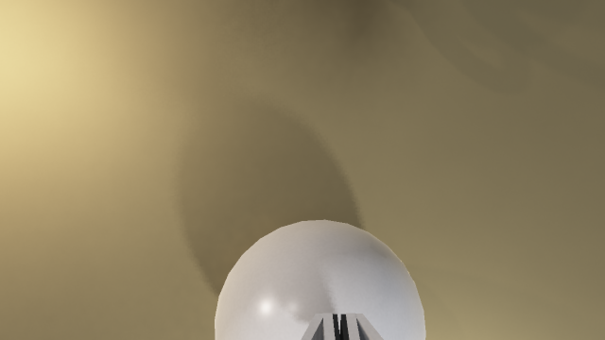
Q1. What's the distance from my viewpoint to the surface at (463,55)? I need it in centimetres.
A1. 20.6

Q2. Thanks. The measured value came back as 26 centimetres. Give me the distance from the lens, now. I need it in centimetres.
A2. 26

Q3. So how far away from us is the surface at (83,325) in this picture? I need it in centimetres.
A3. 23.1

